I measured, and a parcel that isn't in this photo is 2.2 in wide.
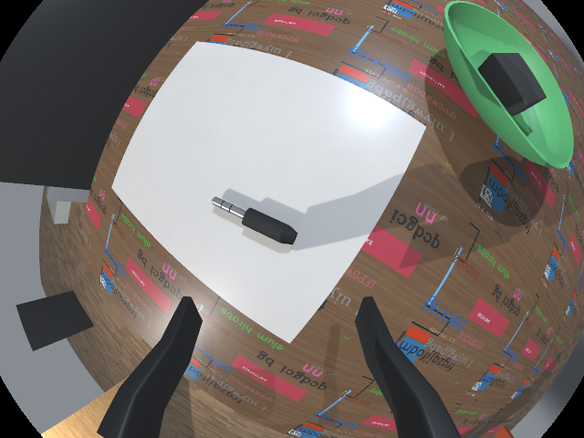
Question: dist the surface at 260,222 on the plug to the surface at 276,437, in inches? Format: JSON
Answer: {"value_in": 80.5}

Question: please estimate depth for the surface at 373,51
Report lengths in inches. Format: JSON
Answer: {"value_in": 5.1}

